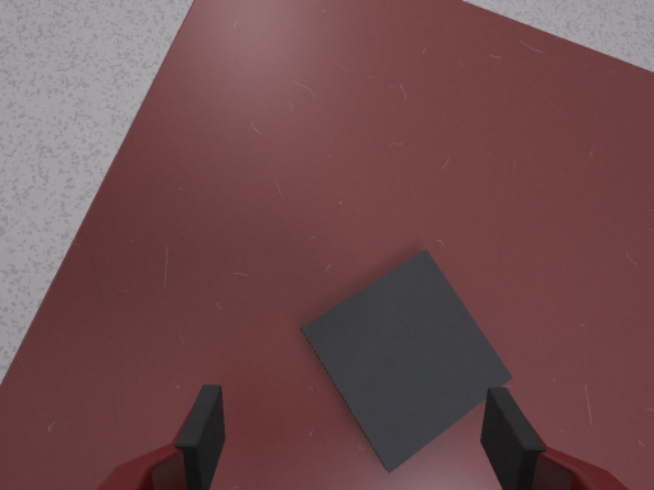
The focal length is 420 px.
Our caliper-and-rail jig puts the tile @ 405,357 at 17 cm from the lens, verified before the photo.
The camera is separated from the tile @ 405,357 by 17 cm.
